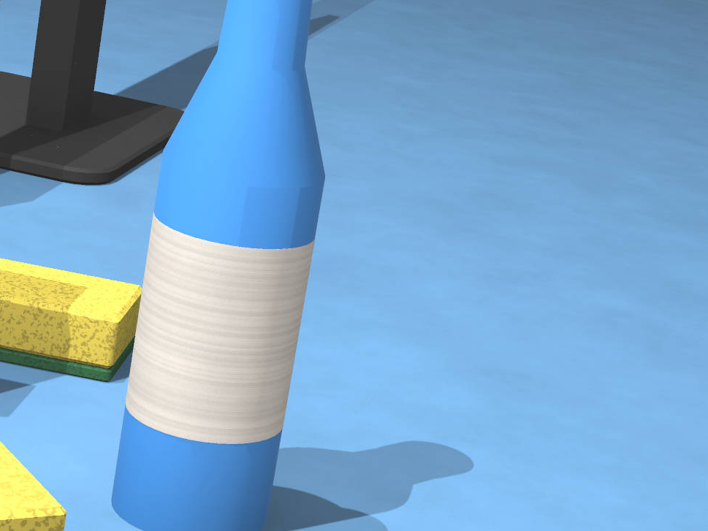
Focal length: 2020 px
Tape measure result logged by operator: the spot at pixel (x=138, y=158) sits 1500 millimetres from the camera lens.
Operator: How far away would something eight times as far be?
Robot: Going by the figure you gave, it's 12000 millimetres.
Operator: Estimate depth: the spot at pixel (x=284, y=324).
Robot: 871 millimetres.
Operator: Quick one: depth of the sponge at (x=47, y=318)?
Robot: 1050 millimetres.
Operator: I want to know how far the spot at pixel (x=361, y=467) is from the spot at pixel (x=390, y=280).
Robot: 337 millimetres
